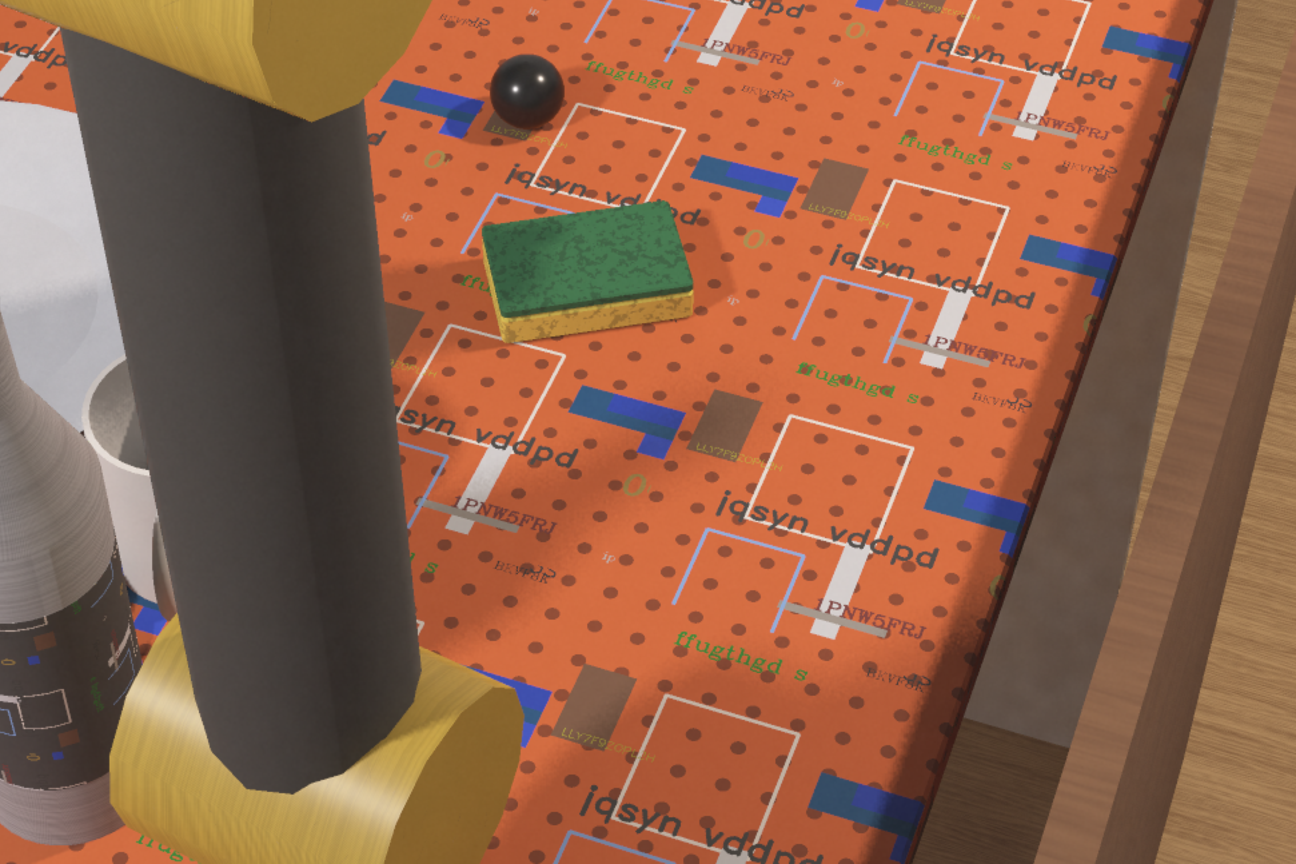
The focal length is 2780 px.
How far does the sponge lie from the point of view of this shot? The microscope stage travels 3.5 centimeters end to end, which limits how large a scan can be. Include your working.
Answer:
Actual size: about 9.8 cm
Opposite edges: (489, 285), (685, 257)
Size in the image = sqrt((685 - 489)^2 + (285 - 257)^2) = 198 px
Distance from the camera = focal length * actual size / size in the image = 2780 * 9.8 / 198 = 137.6 cm
